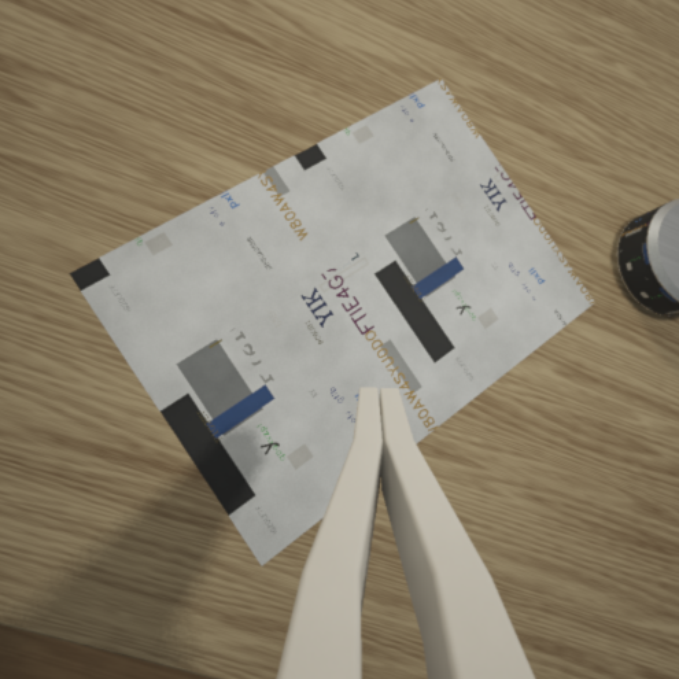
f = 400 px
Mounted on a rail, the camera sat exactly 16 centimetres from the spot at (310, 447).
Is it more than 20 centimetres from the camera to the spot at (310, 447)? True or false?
false

